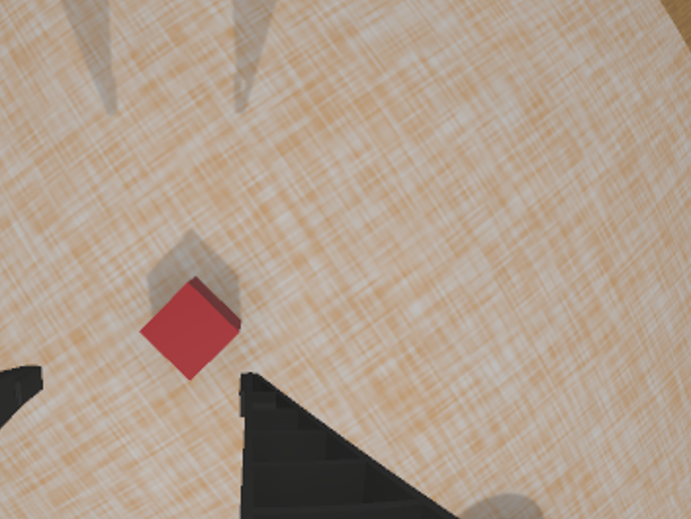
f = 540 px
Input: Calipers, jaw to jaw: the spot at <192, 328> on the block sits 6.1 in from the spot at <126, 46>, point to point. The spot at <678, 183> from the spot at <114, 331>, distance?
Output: 14.2 in
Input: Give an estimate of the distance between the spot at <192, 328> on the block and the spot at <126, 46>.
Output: 6.1 in
